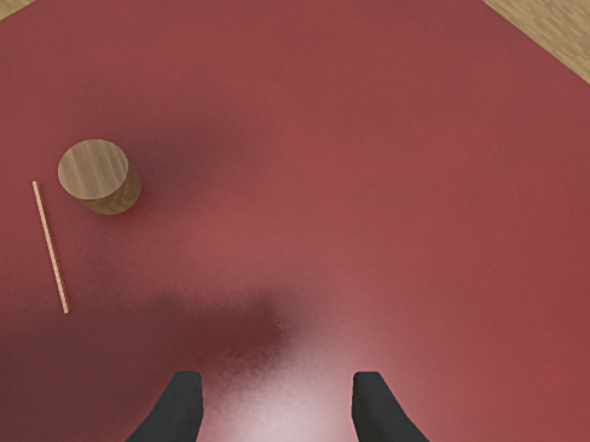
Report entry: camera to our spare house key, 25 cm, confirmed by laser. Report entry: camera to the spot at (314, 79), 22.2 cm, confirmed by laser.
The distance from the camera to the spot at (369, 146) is 21.5 cm.
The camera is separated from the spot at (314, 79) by 22.2 cm.
